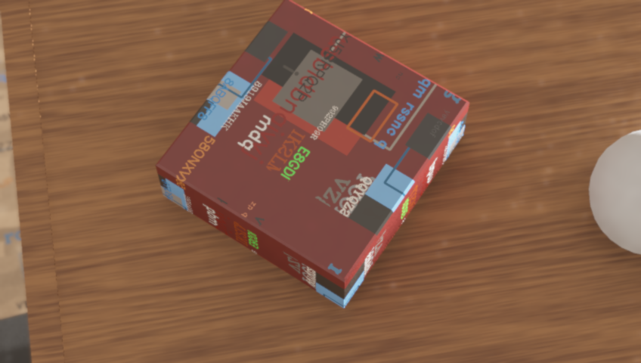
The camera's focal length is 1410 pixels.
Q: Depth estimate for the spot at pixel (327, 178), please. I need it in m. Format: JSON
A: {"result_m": 0.473}
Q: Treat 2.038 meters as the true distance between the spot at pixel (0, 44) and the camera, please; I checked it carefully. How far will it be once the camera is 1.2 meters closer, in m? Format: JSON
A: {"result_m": 0.838}
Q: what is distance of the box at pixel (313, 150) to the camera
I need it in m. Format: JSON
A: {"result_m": 0.467}
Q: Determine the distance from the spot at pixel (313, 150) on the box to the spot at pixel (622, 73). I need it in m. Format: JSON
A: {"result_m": 0.122}
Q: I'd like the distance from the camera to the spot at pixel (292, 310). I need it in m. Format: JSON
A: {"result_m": 0.473}
